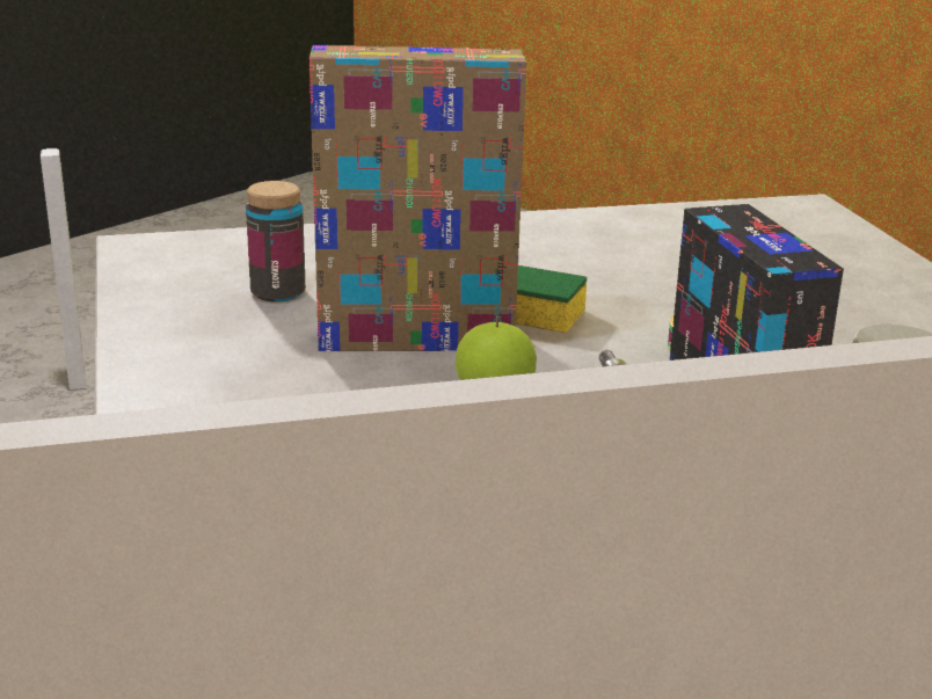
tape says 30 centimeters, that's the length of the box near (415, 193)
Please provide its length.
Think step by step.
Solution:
Real size ≈ 30.0 cm (your figure)
There's nothing to calculate: the length is 30.0 cm.
